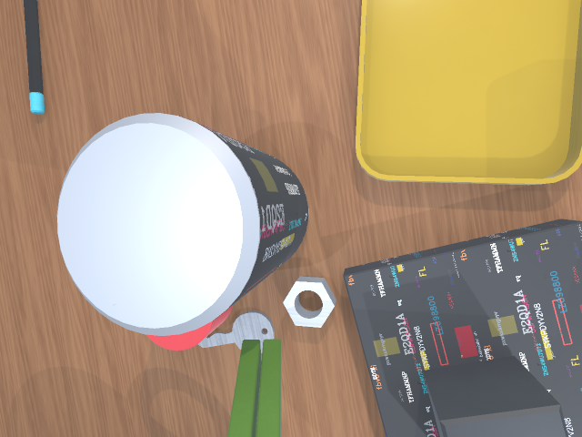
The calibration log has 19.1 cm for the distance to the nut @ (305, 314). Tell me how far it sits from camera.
19.1 cm
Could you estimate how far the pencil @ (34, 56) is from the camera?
21.7 cm
